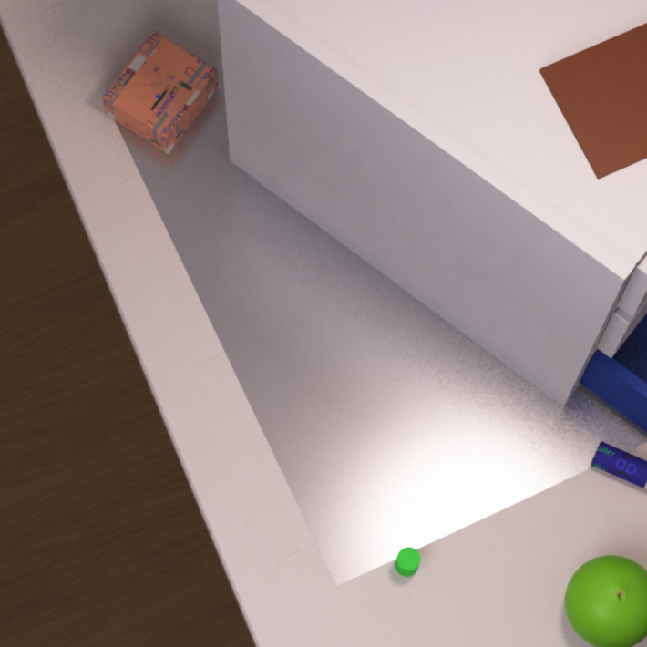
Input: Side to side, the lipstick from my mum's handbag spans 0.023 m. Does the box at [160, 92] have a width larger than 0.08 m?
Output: No
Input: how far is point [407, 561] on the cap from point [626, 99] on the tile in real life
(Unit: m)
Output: 0.36
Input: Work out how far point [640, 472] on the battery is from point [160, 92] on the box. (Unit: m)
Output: 0.43
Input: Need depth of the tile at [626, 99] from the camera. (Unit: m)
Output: 1.21
